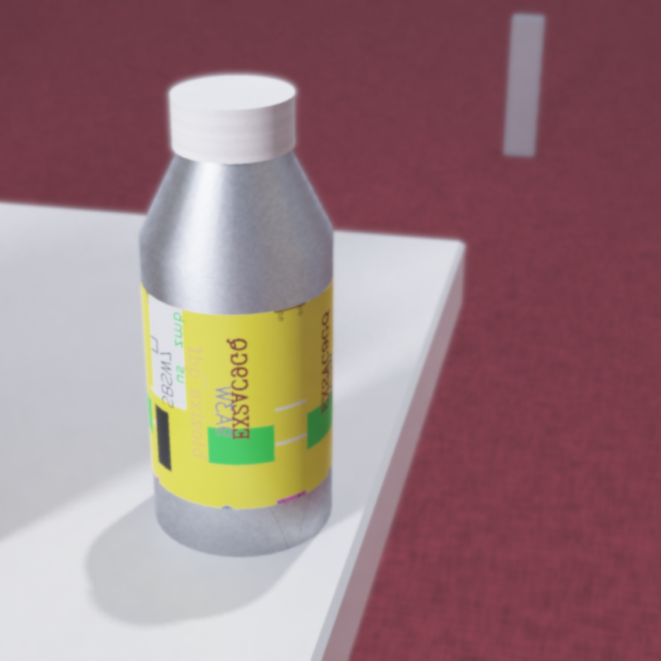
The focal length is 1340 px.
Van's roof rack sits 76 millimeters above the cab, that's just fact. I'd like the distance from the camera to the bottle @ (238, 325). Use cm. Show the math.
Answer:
Real size ≈ 12.3 cm
Edges: (236, 75), (236, 556)
Size in the image = 556 - 75 = 481 px
Depth = focal length · real size / size in the image = 1340 · 12.3 / 481 = 34.3 cm
